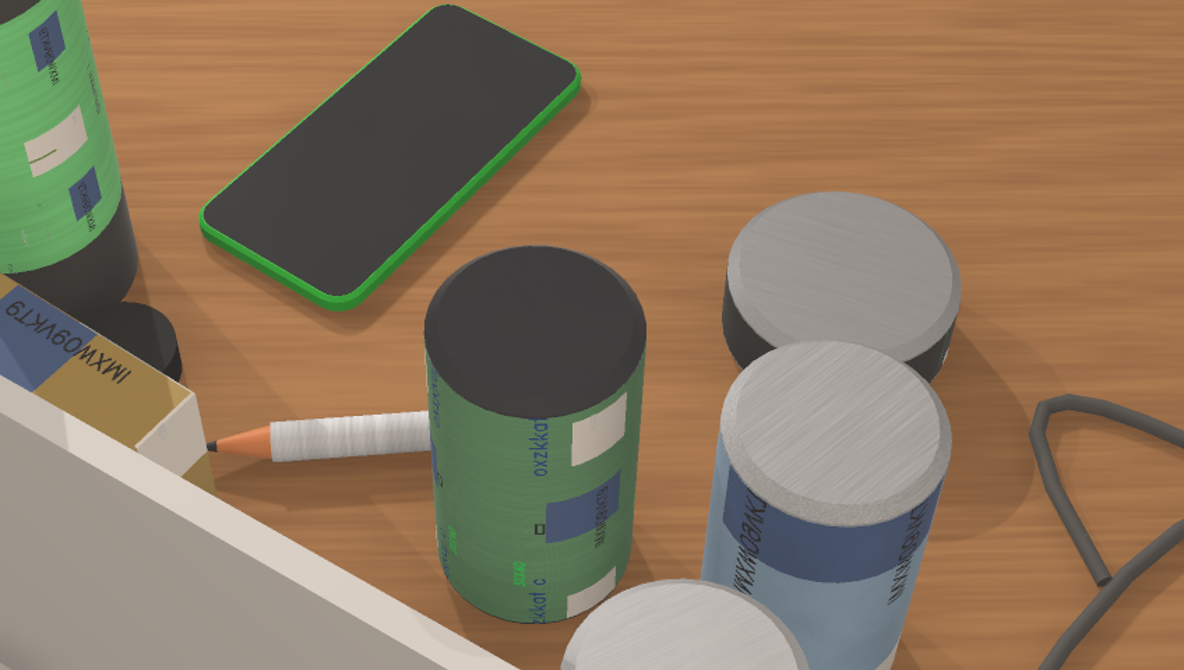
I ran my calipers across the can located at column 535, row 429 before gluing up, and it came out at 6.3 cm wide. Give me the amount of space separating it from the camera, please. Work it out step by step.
Real span ~ 6.3 cm (your figure)
Opposite edges: (430, 434), (638, 434)
Span in the image = 638 - 430 = 208 px
Focal length ~ 1990 px
Depth = focal length * real span / span in the image = 1990 * 6.3 / 208 = 60.3 cm
